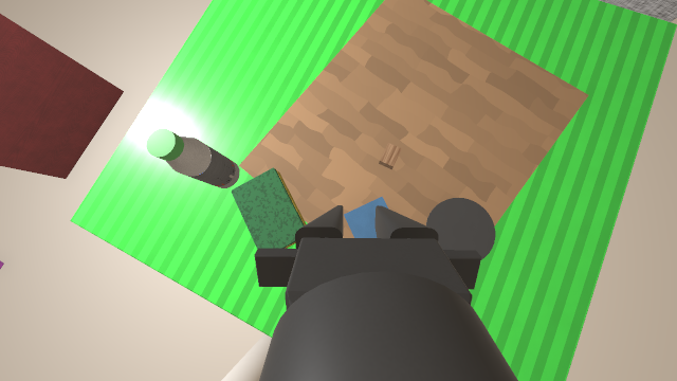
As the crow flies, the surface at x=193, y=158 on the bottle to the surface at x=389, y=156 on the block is 9.6 inches.
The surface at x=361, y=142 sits 14.5 inches from the camera.
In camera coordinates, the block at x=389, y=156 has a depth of 13.7 inches.
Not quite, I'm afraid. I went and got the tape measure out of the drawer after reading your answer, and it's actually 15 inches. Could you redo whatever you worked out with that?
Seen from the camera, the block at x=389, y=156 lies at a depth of 15 inches.
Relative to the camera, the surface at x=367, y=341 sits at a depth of 1.9 inches.
